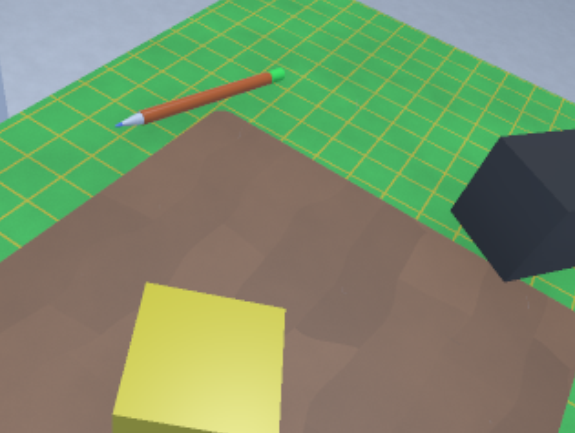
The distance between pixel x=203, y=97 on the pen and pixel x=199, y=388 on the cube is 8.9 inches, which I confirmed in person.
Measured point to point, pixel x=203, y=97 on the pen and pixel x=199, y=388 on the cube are 8.9 inches apart.
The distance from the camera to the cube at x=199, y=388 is 6.7 inches.
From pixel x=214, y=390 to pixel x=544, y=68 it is 131.3 inches.
